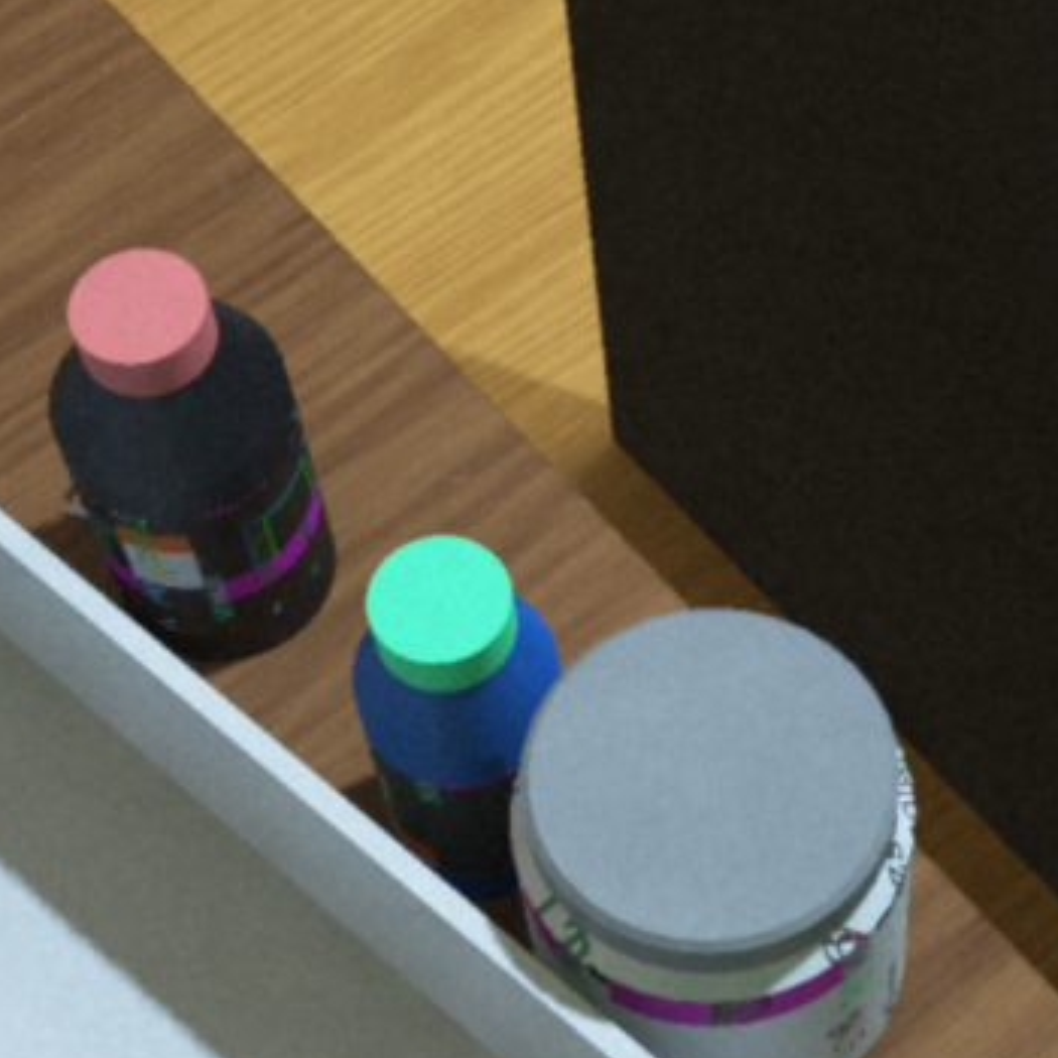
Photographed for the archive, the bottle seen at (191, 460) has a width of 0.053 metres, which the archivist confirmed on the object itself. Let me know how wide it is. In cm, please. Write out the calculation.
Physical size = 5.3 cm (as stated)
So the width is 5.3 cm.
